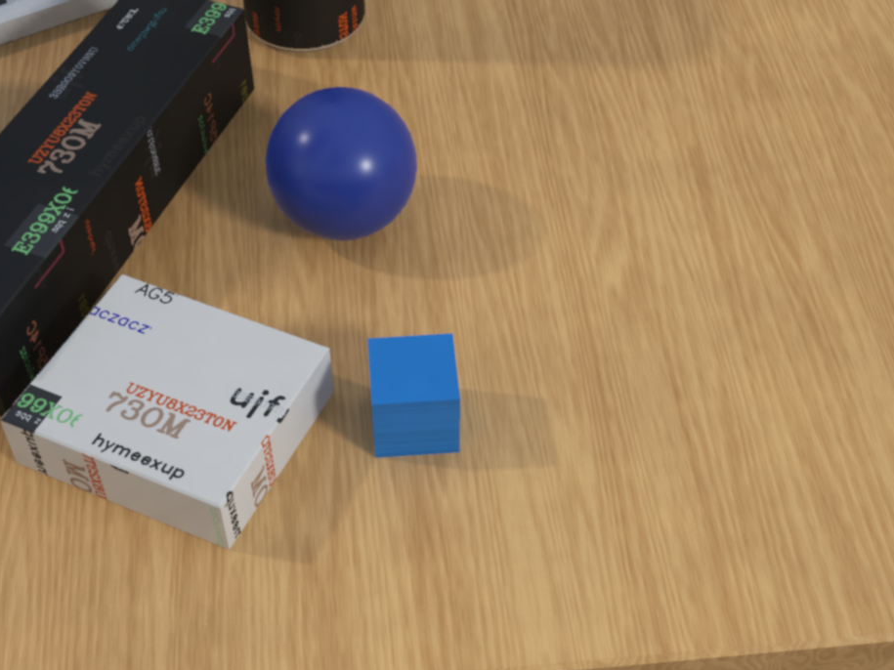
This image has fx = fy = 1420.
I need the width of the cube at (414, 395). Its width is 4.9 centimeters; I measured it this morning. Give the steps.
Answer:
Actual span ≈ 4.9 cm (your figure)
There's nothing to calculate: the width is 4.9 cm.
